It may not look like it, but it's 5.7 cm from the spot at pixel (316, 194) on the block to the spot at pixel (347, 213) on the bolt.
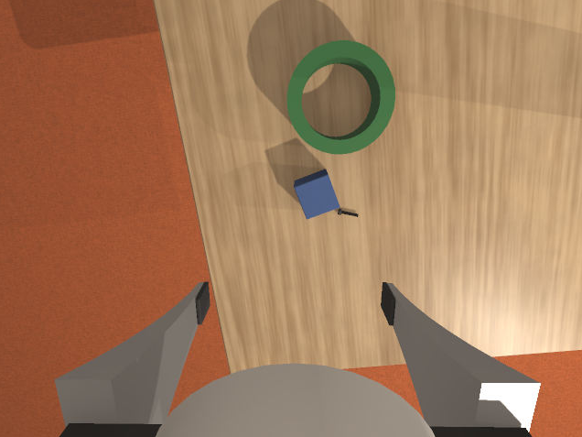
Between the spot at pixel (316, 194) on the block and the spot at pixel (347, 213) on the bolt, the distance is 5.7 cm.
